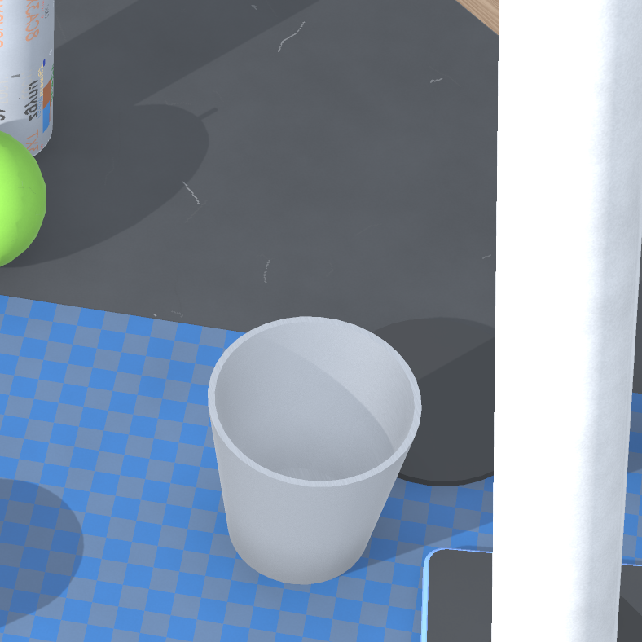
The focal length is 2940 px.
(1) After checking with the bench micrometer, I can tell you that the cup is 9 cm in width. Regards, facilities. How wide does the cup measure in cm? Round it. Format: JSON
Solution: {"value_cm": 9}
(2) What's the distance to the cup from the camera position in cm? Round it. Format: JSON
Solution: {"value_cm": 140}
